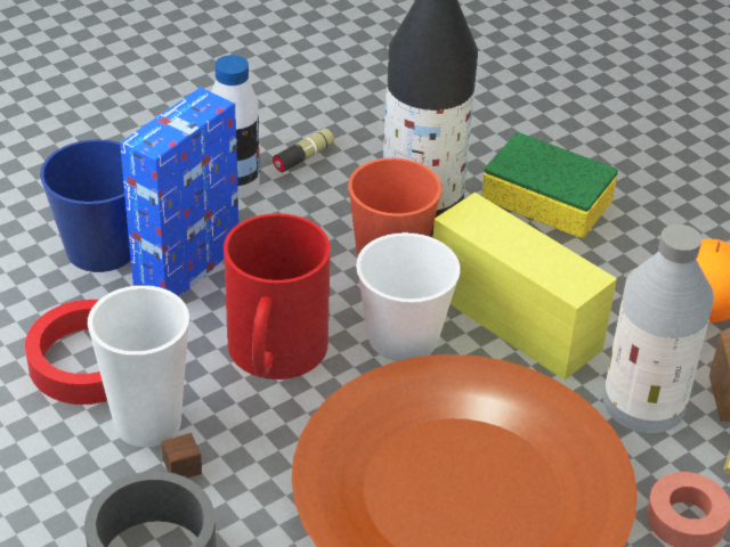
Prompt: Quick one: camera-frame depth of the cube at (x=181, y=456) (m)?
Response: Approx. 1.163m.

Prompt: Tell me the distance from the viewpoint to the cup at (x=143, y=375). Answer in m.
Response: Approx. 1.135m.

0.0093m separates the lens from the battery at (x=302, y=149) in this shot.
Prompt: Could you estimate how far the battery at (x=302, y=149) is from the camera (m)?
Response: It looks closer to 1.467m, so I'd double-check that 0.0093m.

